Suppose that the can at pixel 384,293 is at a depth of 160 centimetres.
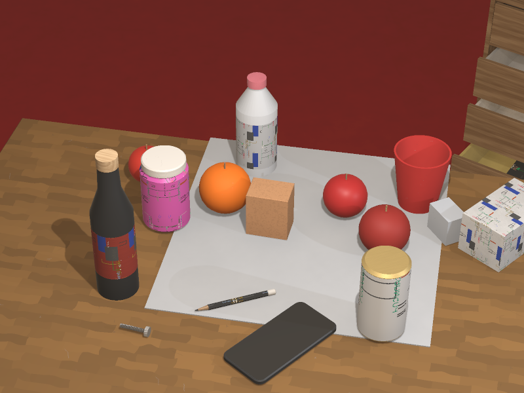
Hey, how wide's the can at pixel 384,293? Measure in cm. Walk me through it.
Distance from the camera = 160.0 cm (as stated)
Edges: (359, 291), (408, 296)
Span in the image = sqrt((408 - 359)^2 + (296 - 291)^2) = 49 px
Focal length ≈ 1210 px
Physical span = distance from the camera * span in the image / focal length = 160.0 * 49 / 1210 = 6.5 cm
